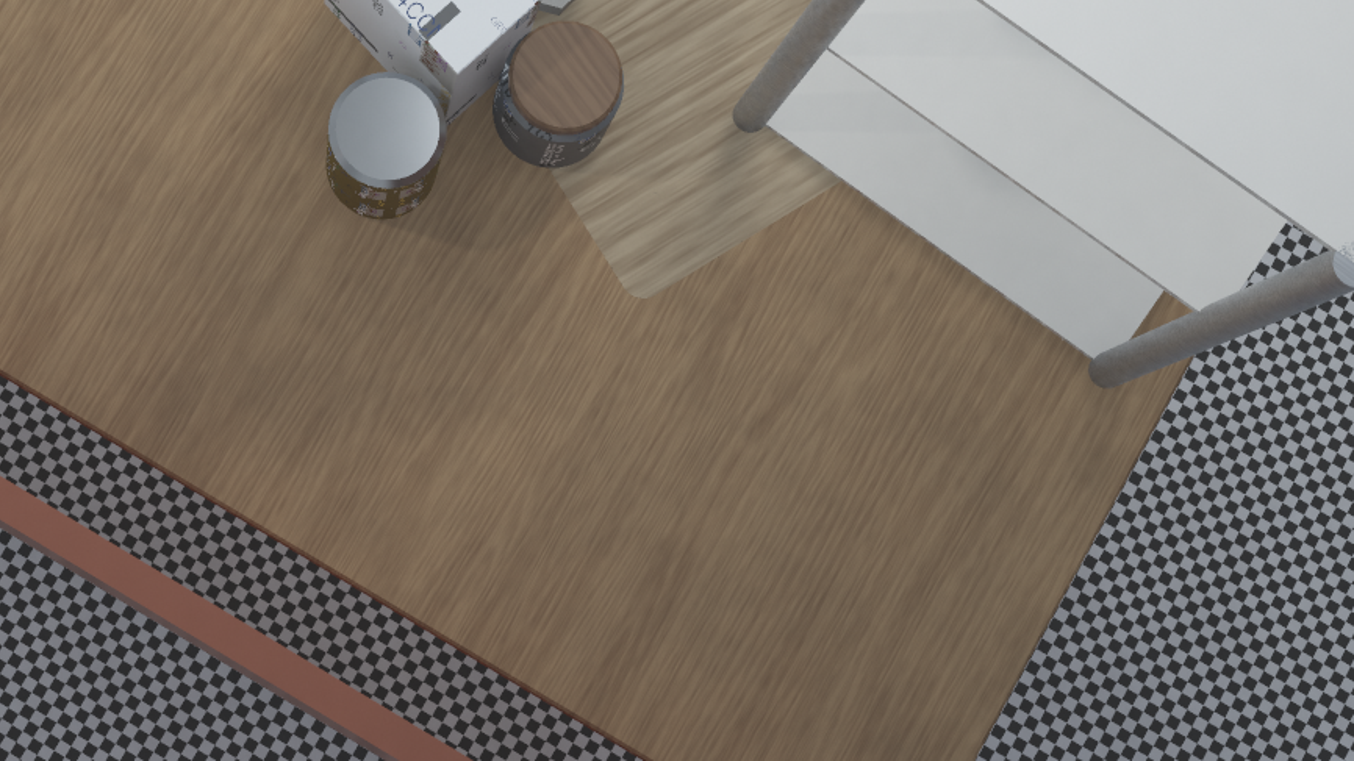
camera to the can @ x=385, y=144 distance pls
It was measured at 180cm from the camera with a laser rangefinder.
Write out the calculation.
Distance from the camera ≈ 180.0 cm (as stated)
No estimate is needed, so the answer is 180.0 cm.
